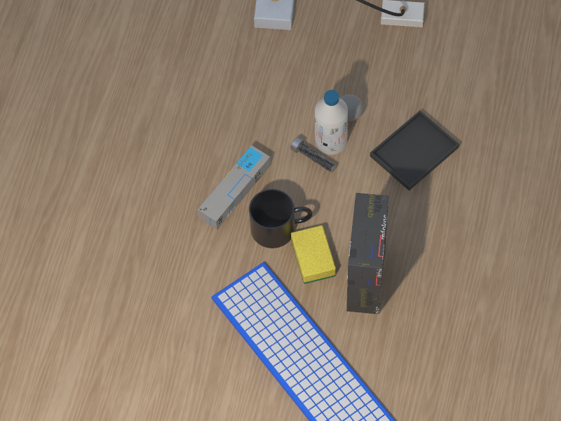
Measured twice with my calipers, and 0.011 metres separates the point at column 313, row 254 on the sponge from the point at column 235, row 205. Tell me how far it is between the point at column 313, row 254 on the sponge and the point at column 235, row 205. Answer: I think there's been a mix-up: it looks like 0.21 metres, not 0.011 metres.
